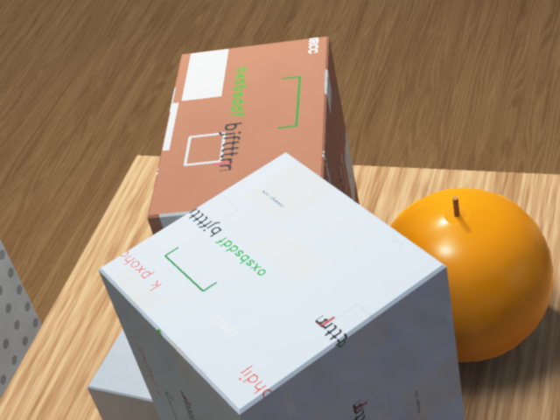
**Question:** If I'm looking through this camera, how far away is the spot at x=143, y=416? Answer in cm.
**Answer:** 50.1cm

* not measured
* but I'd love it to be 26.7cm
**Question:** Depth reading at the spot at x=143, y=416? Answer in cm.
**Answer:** 50.1cm

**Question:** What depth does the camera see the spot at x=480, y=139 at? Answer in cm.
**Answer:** 167.3cm

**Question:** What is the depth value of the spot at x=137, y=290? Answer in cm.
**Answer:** 31.2cm

